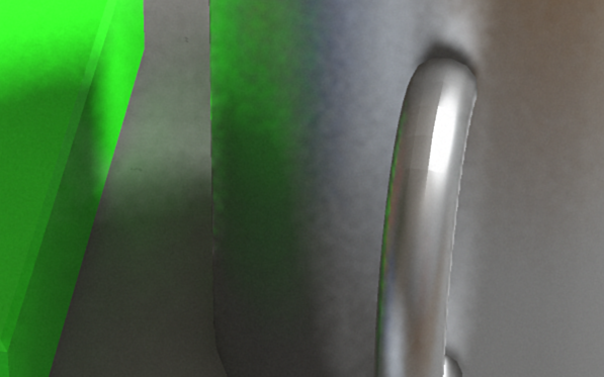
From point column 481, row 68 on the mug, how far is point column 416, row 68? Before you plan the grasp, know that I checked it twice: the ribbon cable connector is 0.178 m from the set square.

About 0.009 m.

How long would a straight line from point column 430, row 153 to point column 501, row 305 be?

About 0.052 m.

